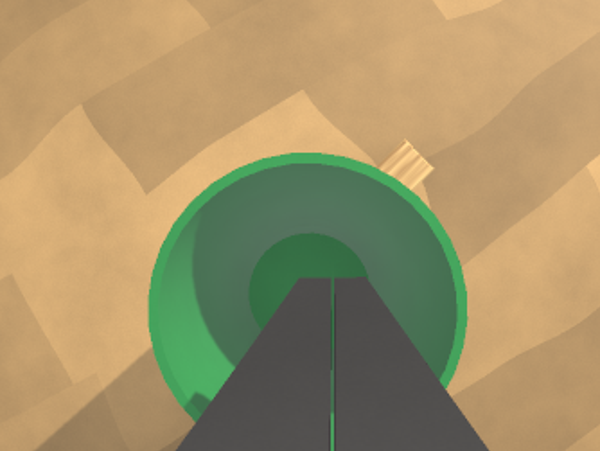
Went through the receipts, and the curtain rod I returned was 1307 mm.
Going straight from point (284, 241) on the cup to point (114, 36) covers 139 mm.
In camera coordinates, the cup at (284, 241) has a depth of 252 mm.
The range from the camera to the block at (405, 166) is 228 mm.
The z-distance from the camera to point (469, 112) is 258 mm.
